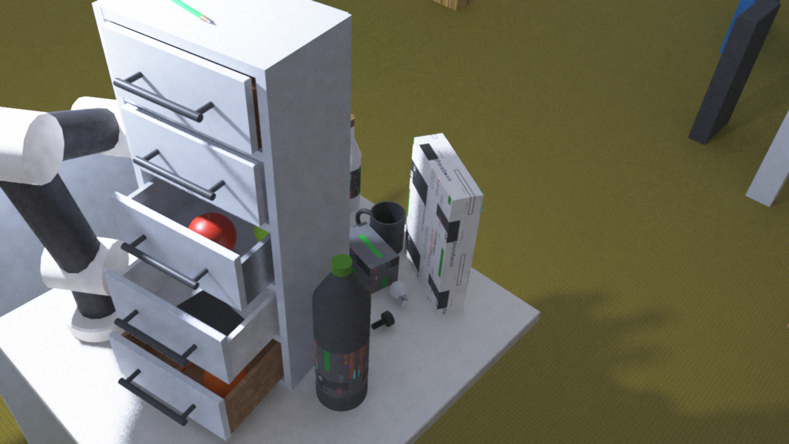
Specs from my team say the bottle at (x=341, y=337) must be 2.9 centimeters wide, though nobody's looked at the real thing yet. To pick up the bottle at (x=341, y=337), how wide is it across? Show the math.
Depth ≈ 104.0 cm
Opposite edges: (313, 332), (369, 332)
Span in pixels = 369 − 313 = 56 px
Focal length ≈ 690 px
True span = depth × span in pixels / focal length = 104.0 × 56 / 690 = 8.4 cm
